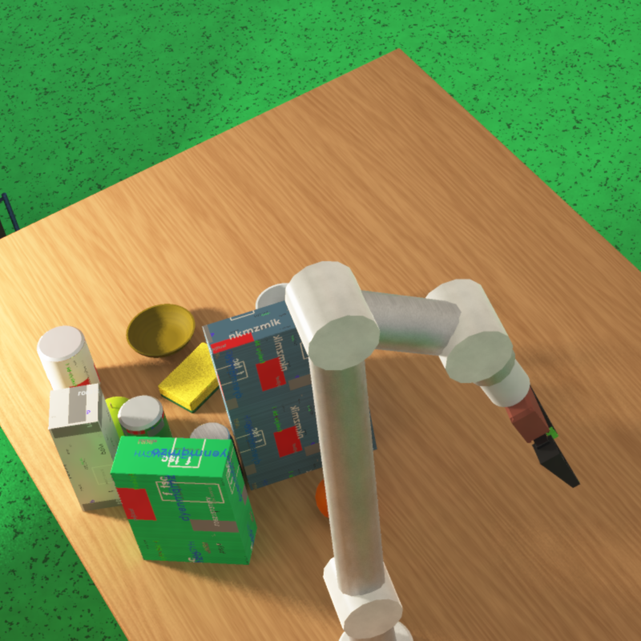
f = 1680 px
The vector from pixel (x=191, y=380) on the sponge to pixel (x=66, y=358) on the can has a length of 0.19 metres.
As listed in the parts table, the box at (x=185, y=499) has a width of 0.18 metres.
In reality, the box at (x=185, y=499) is 0.18 metres wide.
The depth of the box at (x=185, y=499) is 2.28 metres.
